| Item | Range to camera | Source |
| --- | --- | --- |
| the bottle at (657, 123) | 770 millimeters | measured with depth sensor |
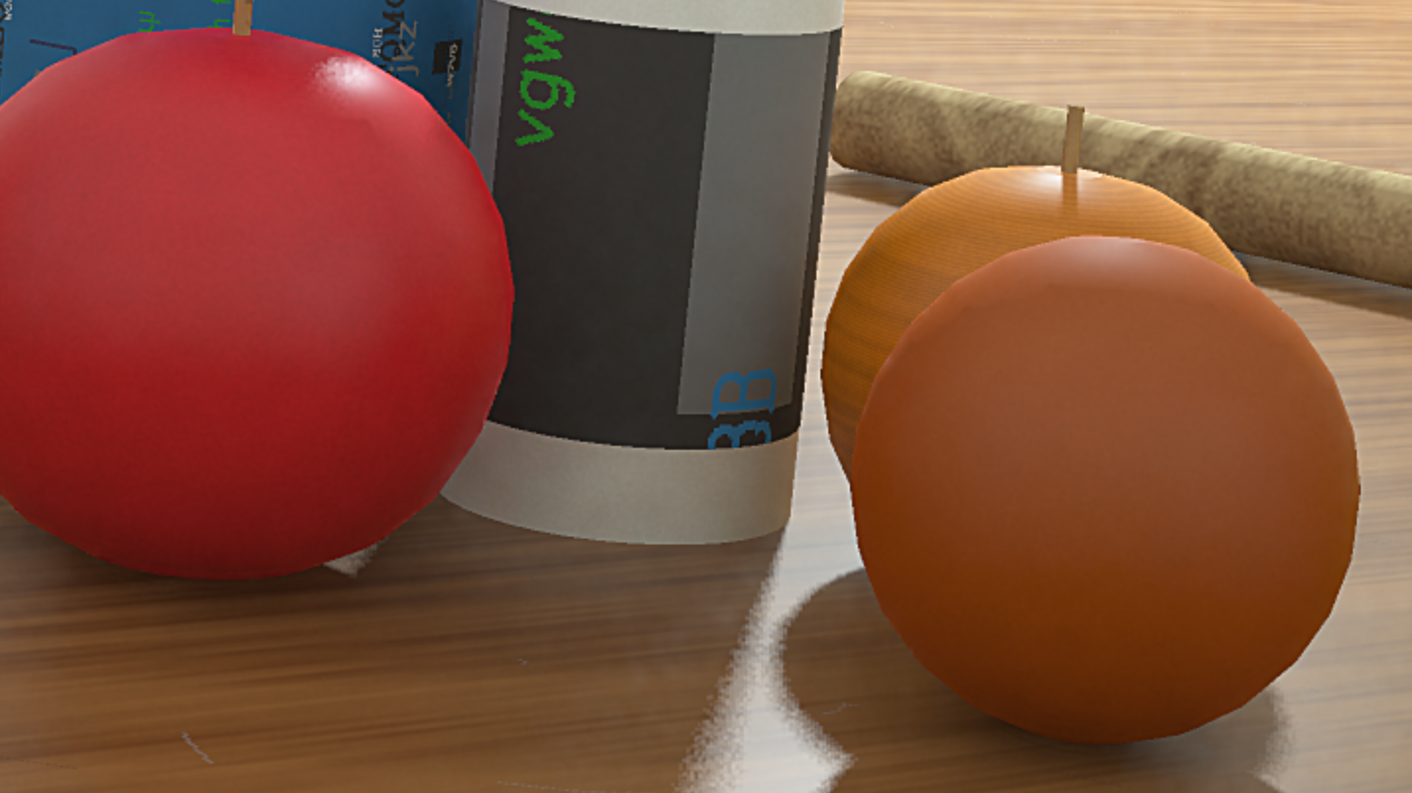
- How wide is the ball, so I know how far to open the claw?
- 84 millimeters
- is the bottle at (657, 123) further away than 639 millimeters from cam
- yes
